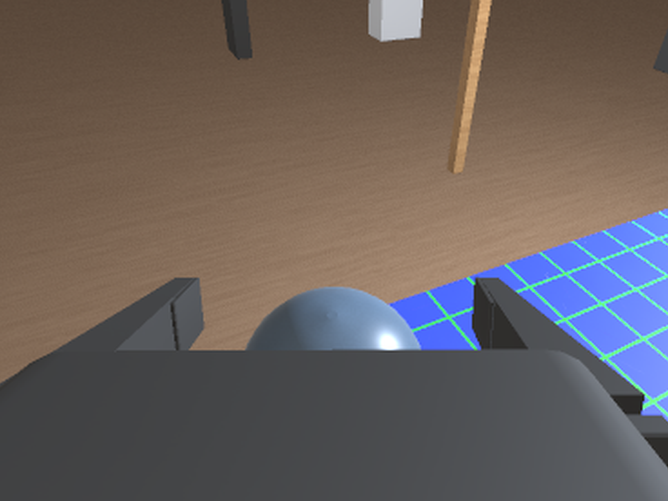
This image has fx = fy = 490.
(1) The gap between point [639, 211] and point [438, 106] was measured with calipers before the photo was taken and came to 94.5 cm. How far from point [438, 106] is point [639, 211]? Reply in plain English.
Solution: Straight line: 94.5 cm.
